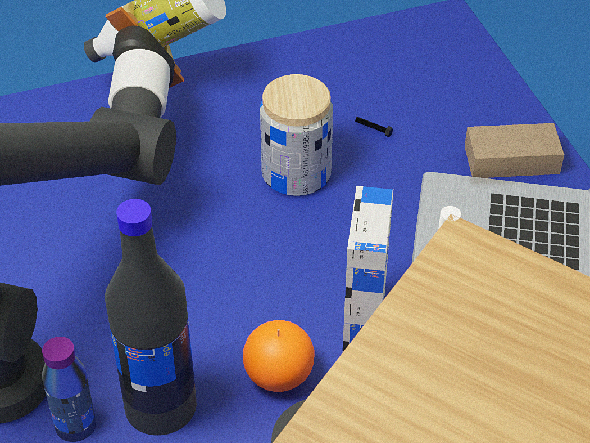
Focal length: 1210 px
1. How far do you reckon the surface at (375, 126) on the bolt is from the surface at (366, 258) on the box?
About 15.9 in
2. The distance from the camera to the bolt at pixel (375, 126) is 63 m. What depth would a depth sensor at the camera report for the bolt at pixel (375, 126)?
That 63 m doesn't fit this picture. I'd estimate 63.2 in.
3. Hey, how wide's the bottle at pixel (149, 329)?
About 2.9 in
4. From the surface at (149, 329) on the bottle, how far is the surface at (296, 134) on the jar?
About 14.9 in
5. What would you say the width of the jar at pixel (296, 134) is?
About 3.4 in
